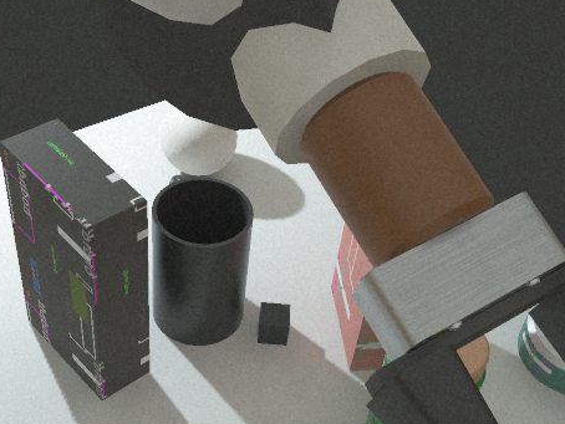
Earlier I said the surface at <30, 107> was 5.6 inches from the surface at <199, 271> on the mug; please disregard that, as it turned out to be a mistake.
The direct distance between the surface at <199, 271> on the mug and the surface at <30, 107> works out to 66.5 inches.
